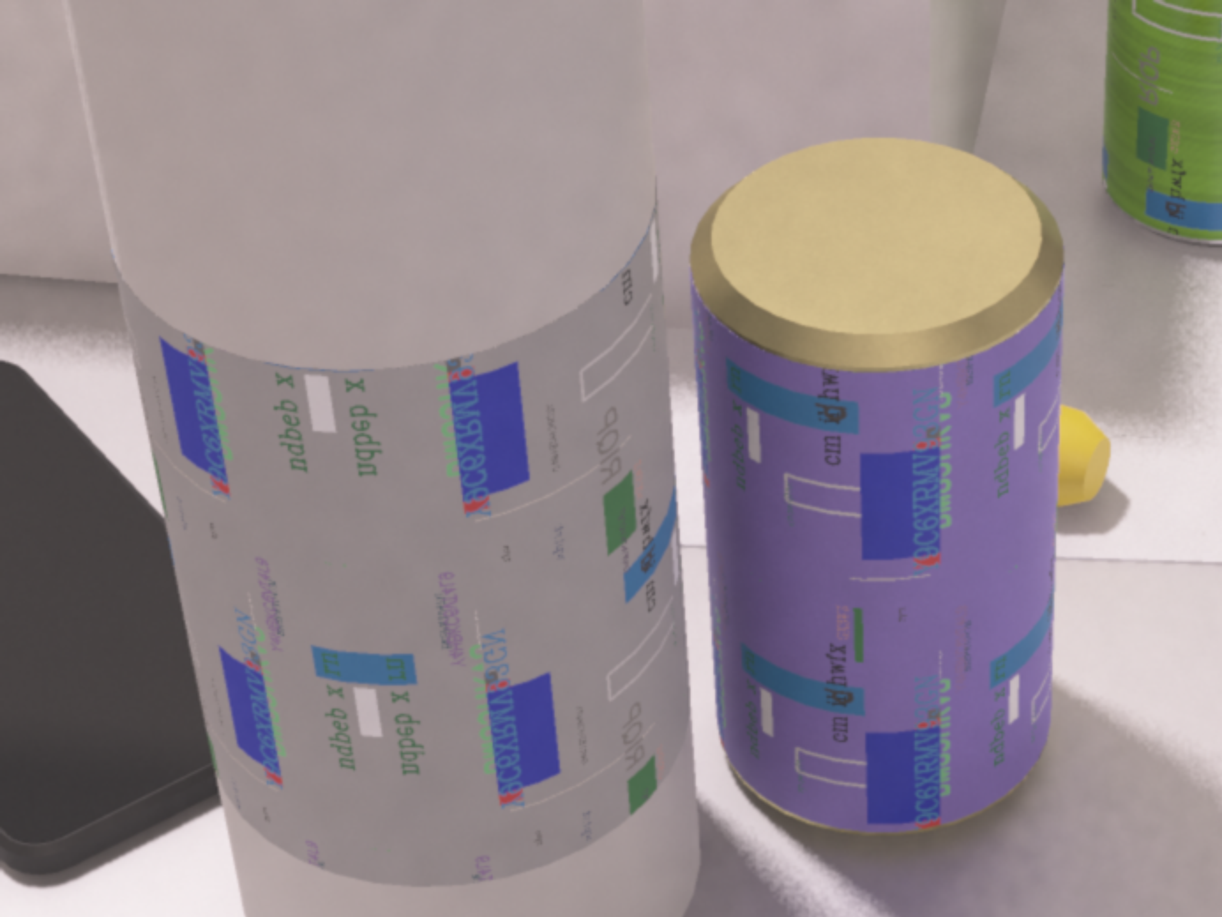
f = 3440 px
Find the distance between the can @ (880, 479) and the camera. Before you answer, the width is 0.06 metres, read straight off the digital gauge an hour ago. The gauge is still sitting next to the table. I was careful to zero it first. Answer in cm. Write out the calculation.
Real size = 6.0 cm (as stated)
Opposite edges: (703, 486), (1056, 486)
Size in pixels = 1056 - 703 = 353 px
Depth = focal length * real size / size in pixels = 3440 * 6.0 / 353 = 58.5 cm
